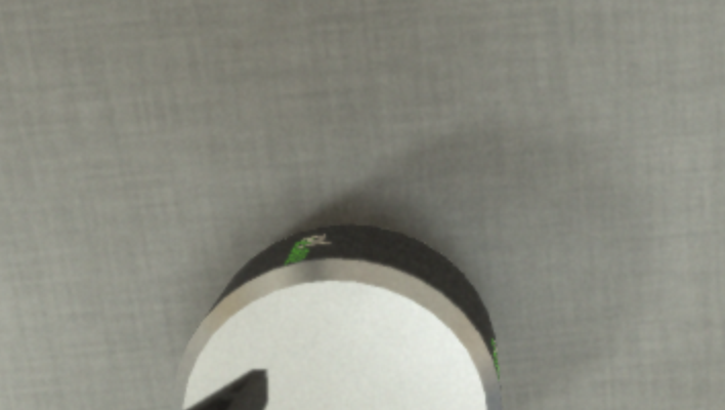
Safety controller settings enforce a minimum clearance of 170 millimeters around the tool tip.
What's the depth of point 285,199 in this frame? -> Approx. 237 millimeters.
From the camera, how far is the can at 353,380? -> Approx. 212 millimeters.
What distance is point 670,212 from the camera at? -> Approx. 224 millimeters.
